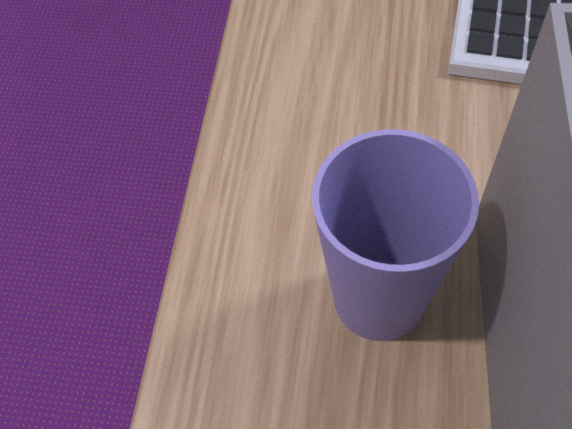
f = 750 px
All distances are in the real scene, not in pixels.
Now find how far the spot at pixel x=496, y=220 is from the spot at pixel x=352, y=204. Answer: About 7.5cm.
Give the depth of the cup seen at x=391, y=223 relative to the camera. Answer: About 39.7cm.
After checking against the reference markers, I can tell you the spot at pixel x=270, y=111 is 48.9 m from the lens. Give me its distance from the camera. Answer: Roughly 48.9cm. The 48.9 m figure must have the wrong number or unit.
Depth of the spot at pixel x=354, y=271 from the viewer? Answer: About 32.2cm.
